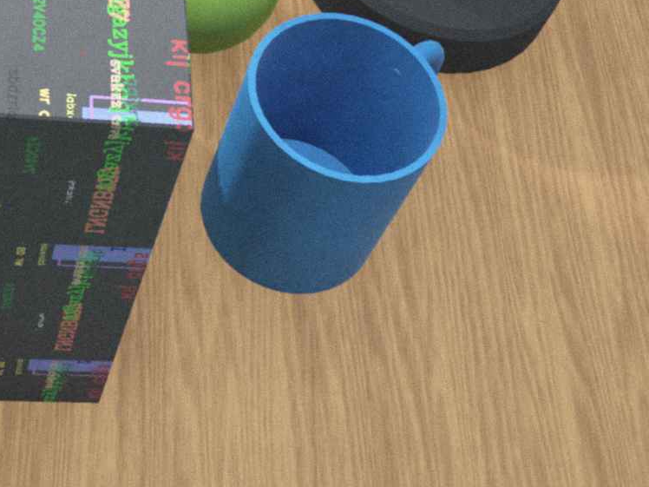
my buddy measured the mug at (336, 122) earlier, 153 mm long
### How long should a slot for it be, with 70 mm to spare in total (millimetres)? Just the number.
223

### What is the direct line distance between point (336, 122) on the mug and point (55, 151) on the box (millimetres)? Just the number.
309

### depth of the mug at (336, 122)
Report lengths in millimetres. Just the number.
737

